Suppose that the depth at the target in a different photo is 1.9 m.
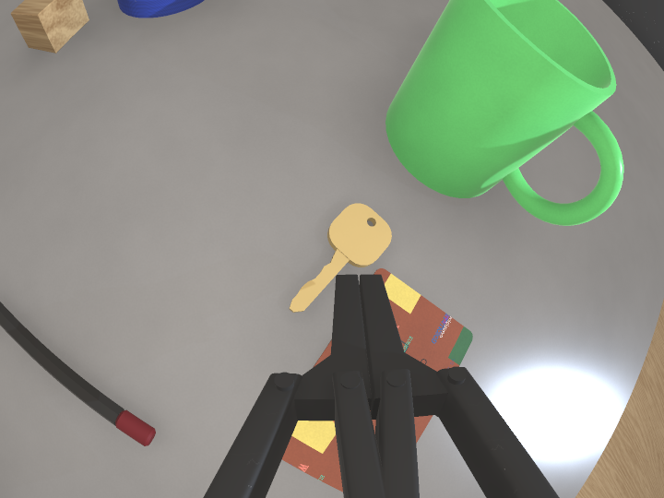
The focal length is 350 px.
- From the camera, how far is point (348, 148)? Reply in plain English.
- I'd estimate 0.155 m.
